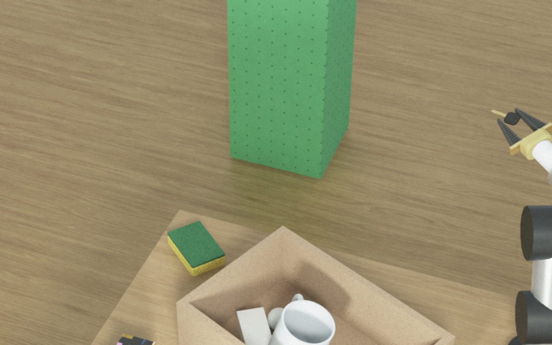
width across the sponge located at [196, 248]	7 centimetres
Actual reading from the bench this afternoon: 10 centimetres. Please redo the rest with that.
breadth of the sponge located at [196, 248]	10 centimetres
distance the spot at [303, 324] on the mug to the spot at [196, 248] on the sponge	40 centimetres
